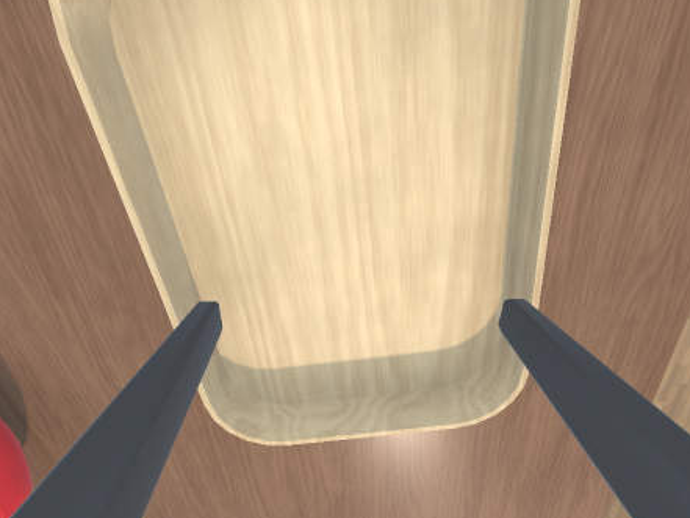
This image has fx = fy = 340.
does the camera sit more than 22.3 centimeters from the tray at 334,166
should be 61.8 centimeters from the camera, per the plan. no
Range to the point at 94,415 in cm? around 23.8 centimeters
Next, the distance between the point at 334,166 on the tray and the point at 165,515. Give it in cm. around 32.9 centimeters
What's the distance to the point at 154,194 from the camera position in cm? around 16 centimeters
